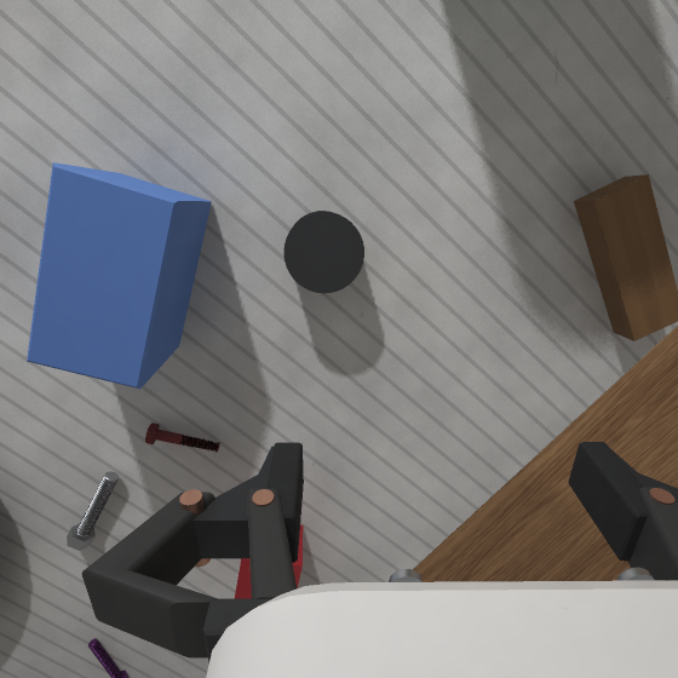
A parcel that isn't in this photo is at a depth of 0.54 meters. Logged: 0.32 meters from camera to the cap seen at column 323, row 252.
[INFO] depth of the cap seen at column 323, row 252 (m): 0.32
